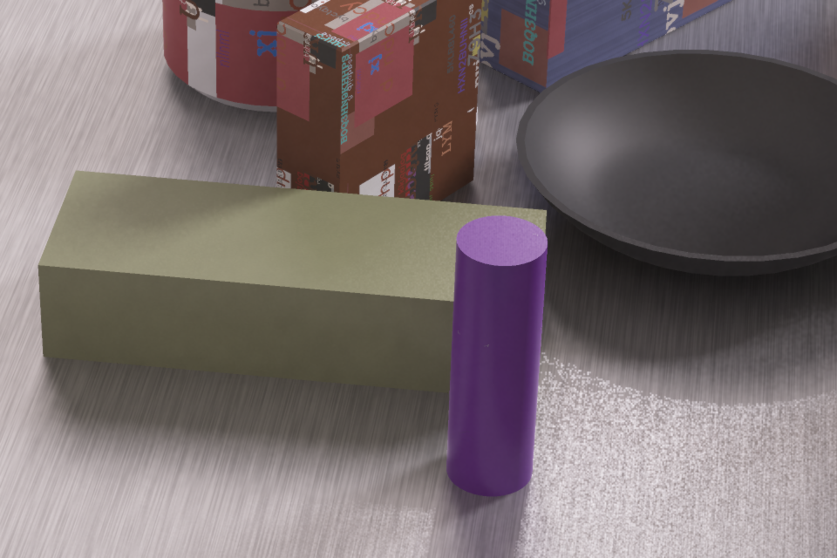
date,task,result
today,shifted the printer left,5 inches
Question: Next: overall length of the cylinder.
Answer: 3.5 inches.

